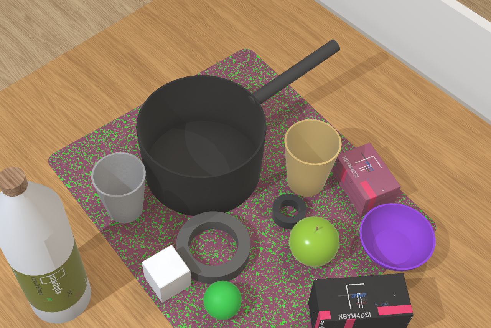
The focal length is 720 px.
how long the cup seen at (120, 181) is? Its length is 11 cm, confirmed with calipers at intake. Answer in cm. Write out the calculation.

Actual span = 11.0 cm (your figure)
There's nothing to calculate: the length is 11.0 cm.
